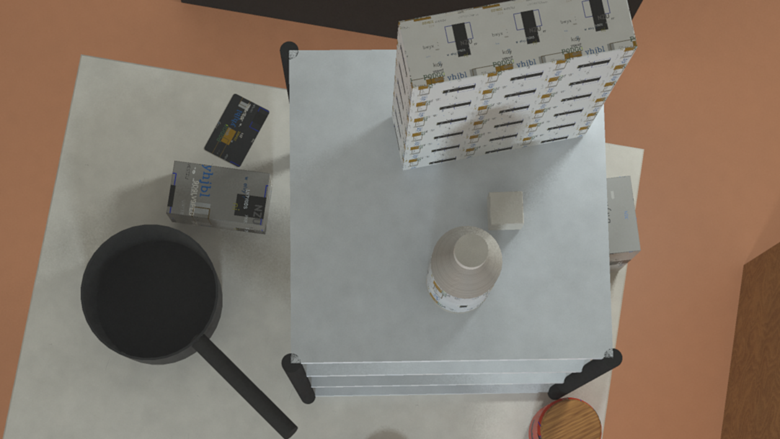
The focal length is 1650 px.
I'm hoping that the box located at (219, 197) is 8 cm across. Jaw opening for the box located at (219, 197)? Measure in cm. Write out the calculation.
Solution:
Depth ≈ 210.2 cm
Opposite edges: (215, 227), (223, 167)
Size in pixels = √((223 − 215)² + (227 − 167)²) = 61 px
True size = depth × size in pixels ÷ focal length = 210.2 × 61 ÷ 1650 = 7.8 cm
